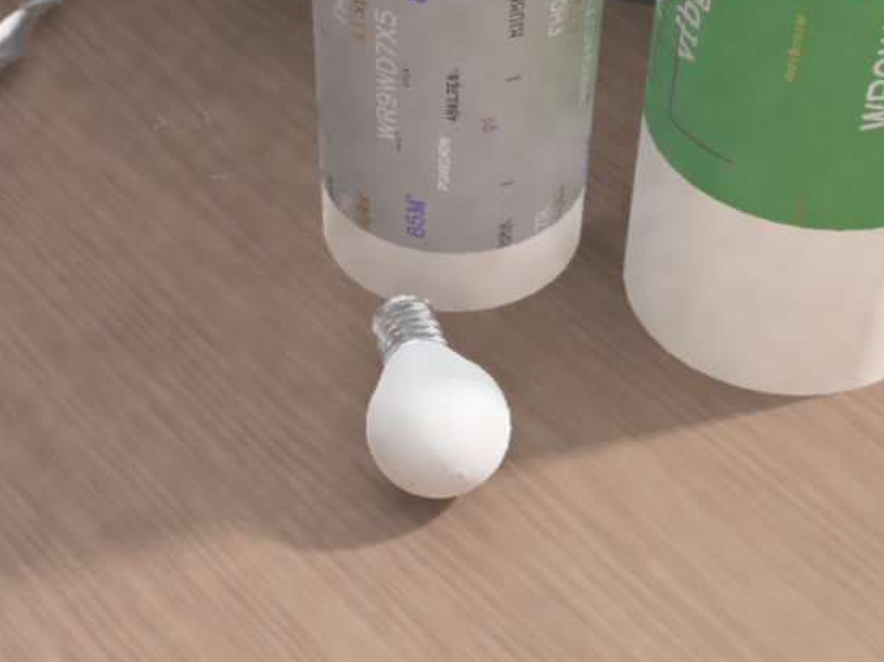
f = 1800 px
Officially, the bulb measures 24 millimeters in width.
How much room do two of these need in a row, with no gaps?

48 millimeters

